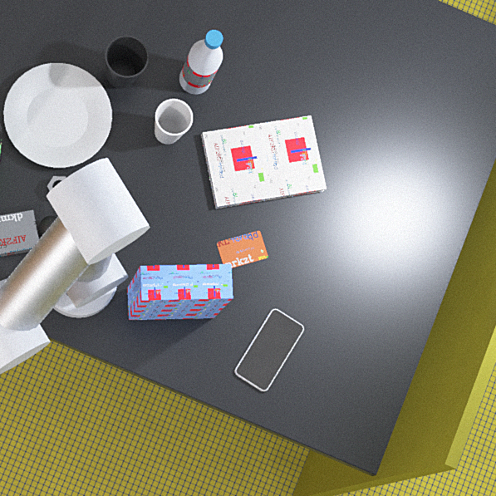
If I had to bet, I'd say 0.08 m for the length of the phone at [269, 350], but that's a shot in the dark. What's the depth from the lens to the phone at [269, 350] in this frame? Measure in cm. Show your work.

Physical span ≈ 14.5 cm
Edges: (249, 382), (289, 316)
Span in the image = √((289 − 249)² + (382 − 316)²) = 77 px
Focal length ≈ 1580 px
Depth = focal length × physical span ÷ span in the image = 1580 × 14.5 ÷ 77 = 297.5 cm
